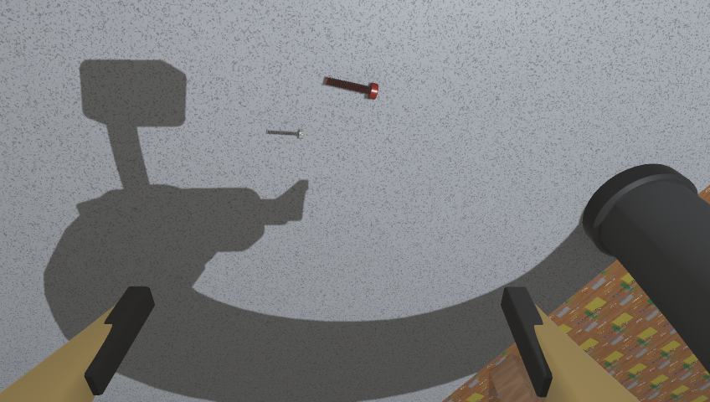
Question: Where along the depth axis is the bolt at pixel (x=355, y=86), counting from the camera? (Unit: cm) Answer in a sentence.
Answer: The bolt at pixel (x=355, y=86) sits about 30 centimetres away.

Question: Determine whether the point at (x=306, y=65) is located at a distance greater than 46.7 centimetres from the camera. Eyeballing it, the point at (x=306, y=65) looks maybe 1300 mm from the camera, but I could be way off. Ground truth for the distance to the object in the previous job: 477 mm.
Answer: no

